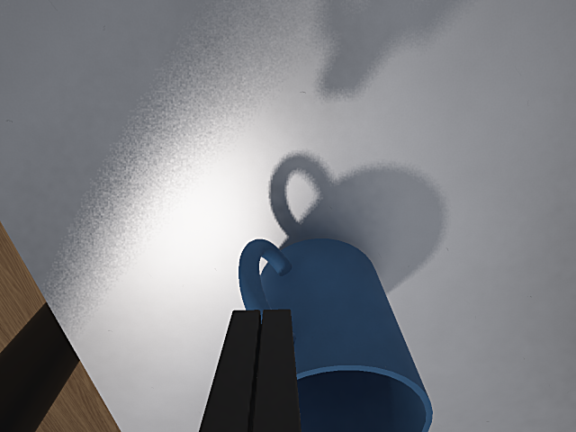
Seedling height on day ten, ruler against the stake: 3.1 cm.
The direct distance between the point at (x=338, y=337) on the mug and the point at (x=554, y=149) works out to 16.8 cm.
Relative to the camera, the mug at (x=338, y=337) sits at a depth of 14.4 cm.
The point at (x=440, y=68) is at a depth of 16.9 cm.
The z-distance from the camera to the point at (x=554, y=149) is 19.1 cm.
